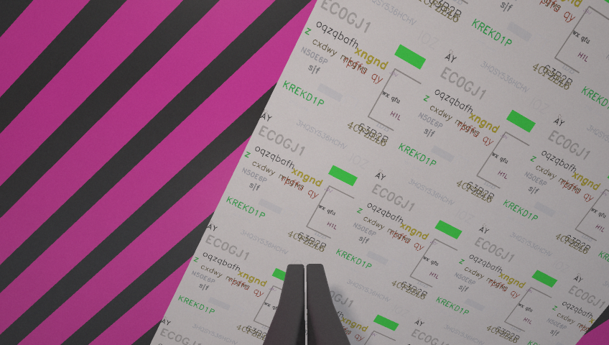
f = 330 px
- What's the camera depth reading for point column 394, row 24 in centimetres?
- 14.2 cm
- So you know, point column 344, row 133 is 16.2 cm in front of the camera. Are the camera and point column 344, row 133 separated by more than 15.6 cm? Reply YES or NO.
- YES
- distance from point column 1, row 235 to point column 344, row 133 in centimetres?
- 18.6 cm
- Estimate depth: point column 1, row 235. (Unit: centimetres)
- 17.2 cm
